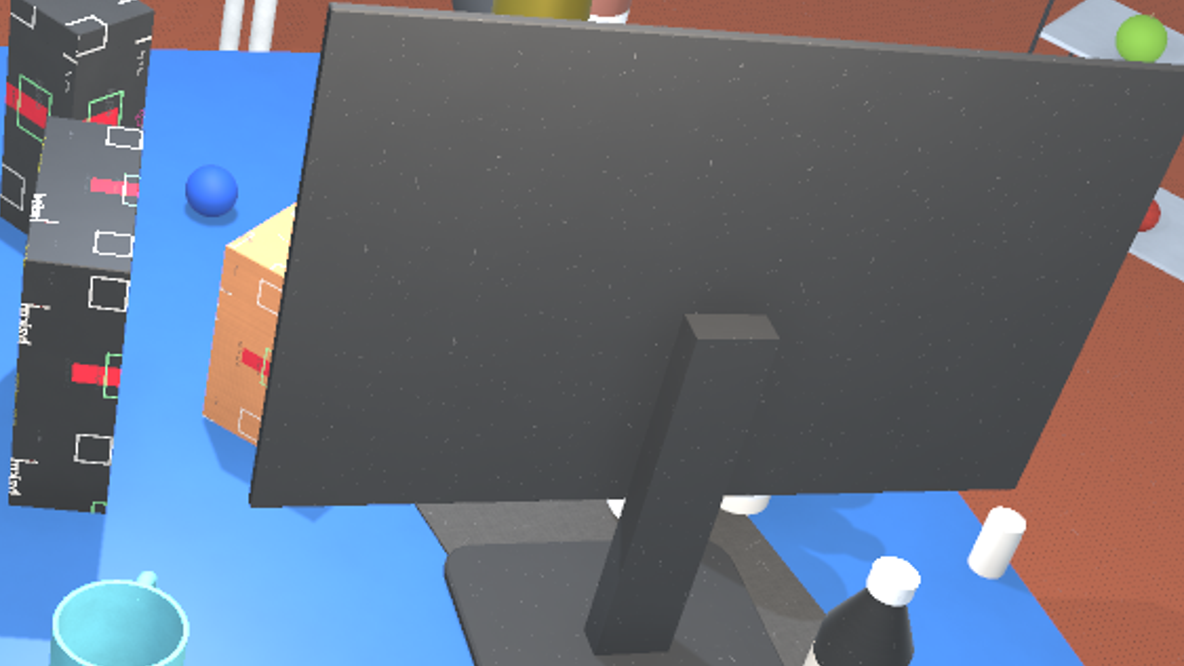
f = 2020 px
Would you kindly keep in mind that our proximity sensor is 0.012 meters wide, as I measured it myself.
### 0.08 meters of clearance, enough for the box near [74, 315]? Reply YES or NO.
YES

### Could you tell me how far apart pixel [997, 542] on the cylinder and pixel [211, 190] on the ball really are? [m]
0.69 meters

